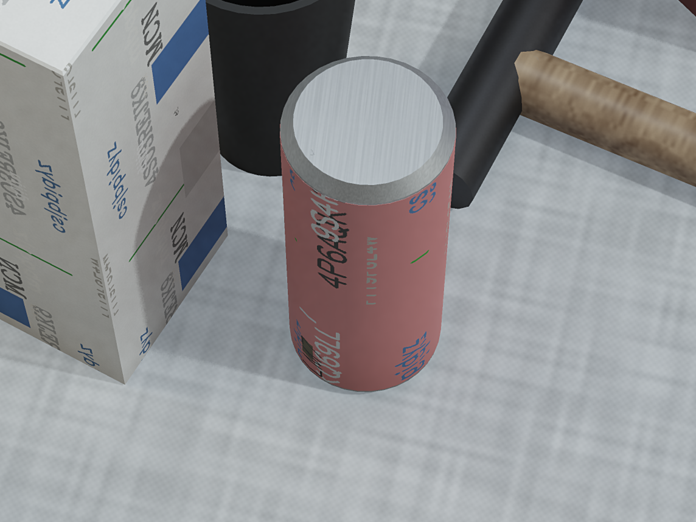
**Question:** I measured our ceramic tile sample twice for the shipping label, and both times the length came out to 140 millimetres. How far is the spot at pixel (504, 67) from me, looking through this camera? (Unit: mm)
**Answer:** approx. 798 millimetres

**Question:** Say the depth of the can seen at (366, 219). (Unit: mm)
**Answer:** approx. 657 millimetres

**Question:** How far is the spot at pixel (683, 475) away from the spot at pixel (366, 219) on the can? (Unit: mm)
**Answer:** approx. 165 millimetres

